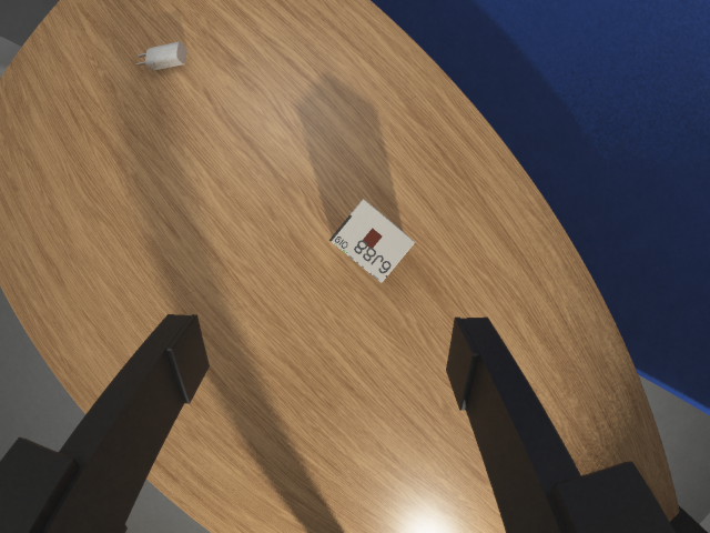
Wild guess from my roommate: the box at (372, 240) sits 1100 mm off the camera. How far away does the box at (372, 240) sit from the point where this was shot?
The box at (372, 240) has a depth from the camera of 332 mm.

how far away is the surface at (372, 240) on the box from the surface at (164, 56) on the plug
The vector from the surface at (164, 56) on the plug to the surface at (372, 240) on the box has a length of 340 mm.

